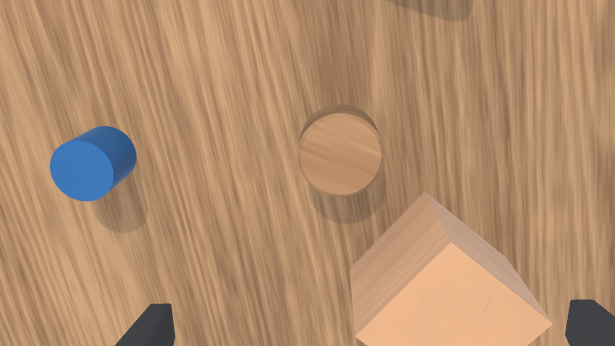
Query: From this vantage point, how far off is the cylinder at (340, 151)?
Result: Around 8 in
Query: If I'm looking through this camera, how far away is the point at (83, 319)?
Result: Around 10 in
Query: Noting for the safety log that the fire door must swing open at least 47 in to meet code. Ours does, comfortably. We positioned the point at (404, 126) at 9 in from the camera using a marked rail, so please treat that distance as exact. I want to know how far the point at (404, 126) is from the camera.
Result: 9 in
